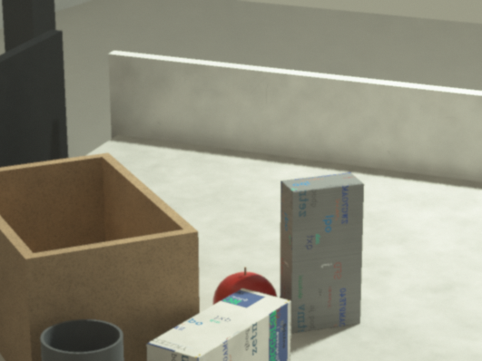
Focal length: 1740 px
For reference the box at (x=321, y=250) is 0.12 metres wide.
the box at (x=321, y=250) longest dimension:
0.23 metres
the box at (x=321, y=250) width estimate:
0.12 metres
